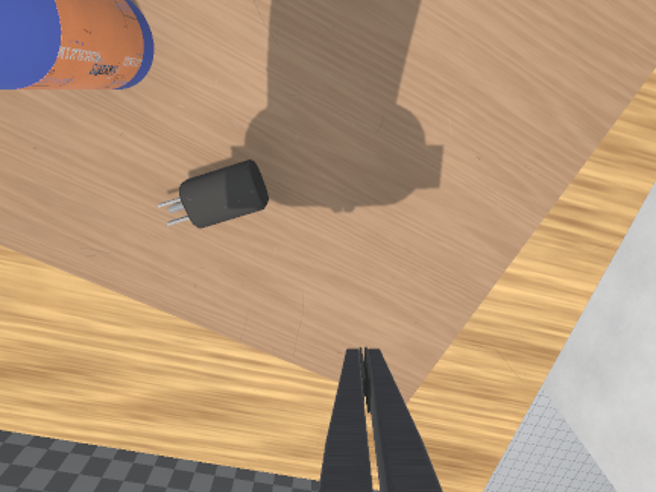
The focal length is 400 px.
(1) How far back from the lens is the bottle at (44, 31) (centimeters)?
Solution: 15.7 cm.
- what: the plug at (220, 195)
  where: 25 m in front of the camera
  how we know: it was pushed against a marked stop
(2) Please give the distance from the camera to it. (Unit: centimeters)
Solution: That 25 m doesn't fit this picture. I'd estimate 24.9 cm.
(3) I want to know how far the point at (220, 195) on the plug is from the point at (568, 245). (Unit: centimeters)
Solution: Roughly 25.2 cm.
